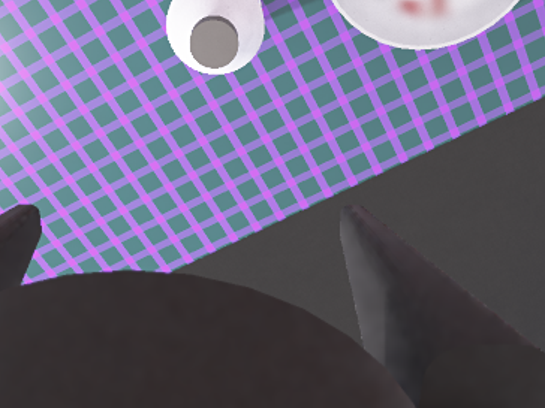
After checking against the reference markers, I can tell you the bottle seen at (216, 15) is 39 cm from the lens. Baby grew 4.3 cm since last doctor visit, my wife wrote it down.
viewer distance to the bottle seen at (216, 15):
39 cm
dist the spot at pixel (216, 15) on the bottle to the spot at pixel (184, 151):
21 cm
